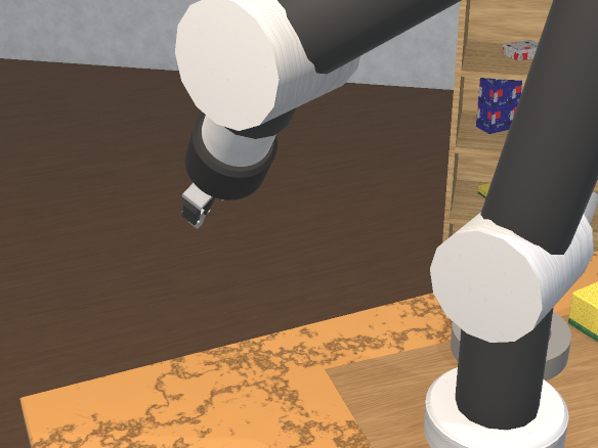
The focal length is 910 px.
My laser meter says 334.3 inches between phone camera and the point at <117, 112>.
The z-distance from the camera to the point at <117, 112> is 334.3 inches.
